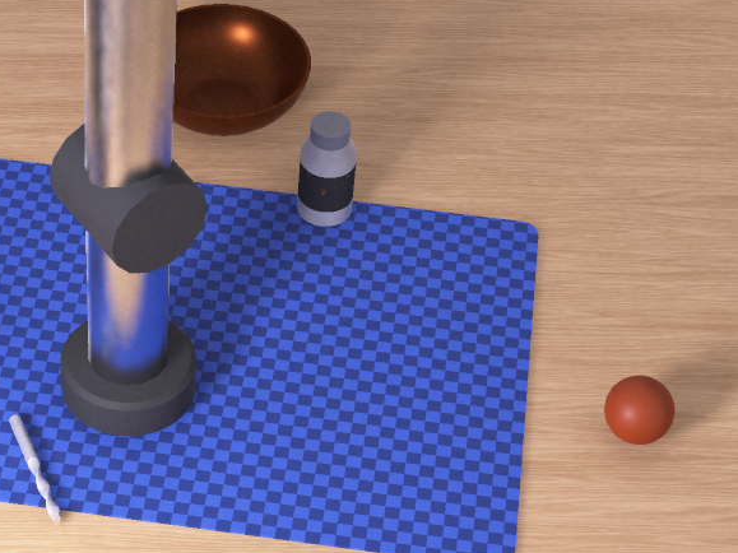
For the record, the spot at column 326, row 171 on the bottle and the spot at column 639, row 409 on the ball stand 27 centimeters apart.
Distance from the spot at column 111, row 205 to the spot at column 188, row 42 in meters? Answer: 0.4 m
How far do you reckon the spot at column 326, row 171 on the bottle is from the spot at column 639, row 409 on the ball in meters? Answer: 0.27 m
